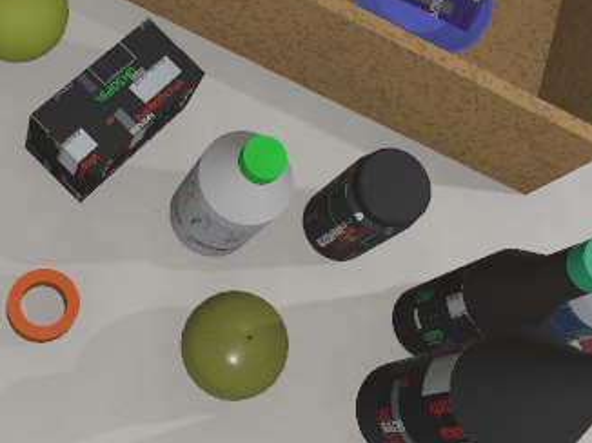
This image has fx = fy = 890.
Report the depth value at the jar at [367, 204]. About 62.6 cm
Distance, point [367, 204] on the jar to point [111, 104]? About 19.5 cm
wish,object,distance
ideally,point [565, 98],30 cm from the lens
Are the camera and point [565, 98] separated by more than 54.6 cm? Yep
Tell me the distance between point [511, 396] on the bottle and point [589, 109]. About 30.9 cm
